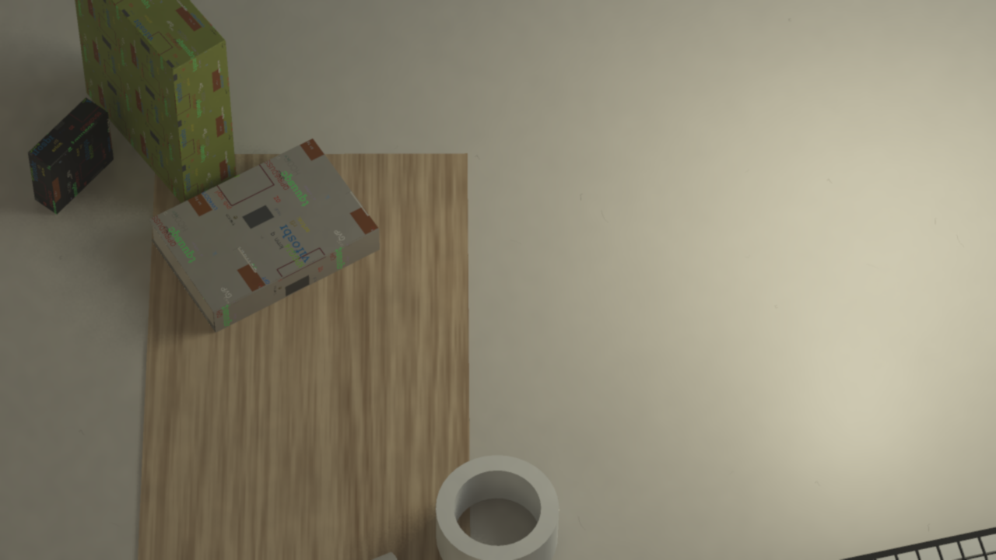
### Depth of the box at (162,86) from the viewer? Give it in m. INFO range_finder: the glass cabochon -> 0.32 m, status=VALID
3.69 m

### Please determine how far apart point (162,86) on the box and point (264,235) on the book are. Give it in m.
0.18 m

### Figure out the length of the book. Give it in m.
0.18 m

